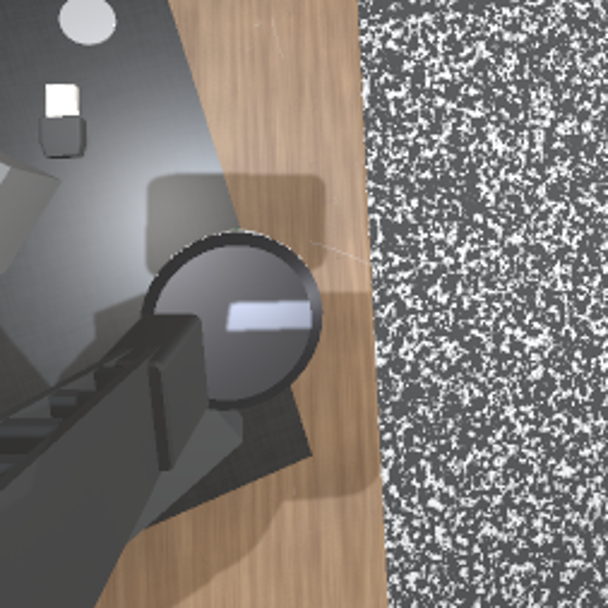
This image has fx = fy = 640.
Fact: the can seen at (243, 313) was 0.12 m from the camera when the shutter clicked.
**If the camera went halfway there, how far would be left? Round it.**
0.06 m

